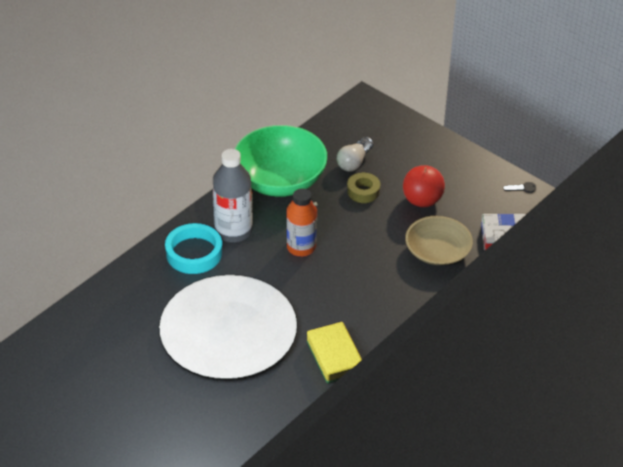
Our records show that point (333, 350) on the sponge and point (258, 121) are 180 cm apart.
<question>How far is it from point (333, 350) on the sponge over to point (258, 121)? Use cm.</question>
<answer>180</answer>
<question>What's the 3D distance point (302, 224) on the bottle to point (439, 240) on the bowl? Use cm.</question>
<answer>24</answer>
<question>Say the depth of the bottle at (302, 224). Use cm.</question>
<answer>230</answer>
